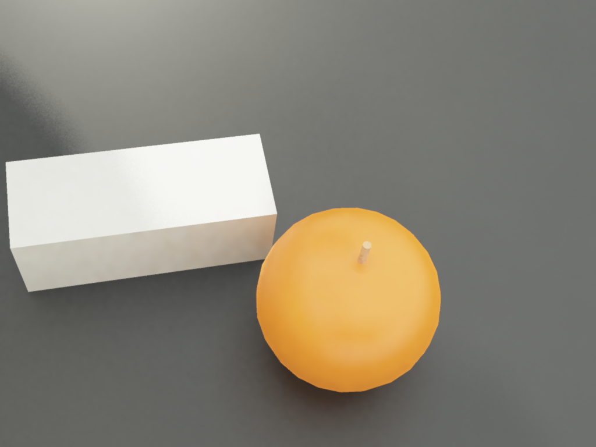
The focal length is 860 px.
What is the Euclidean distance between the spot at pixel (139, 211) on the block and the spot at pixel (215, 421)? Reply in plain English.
From the spot at pixel (139, 211) on the block to the spot at pixel (215, 421) it is 7.4 centimetres.
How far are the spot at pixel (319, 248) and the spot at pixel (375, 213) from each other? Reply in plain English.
The vector from the spot at pixel (319, 248) to the spot at pixel (375, 213) has a length of 2.7 centimetres.
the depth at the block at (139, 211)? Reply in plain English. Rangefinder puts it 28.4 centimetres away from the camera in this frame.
Seen from the camera, the block at (139, 211) lies at a depth of 28.4 centimetres.
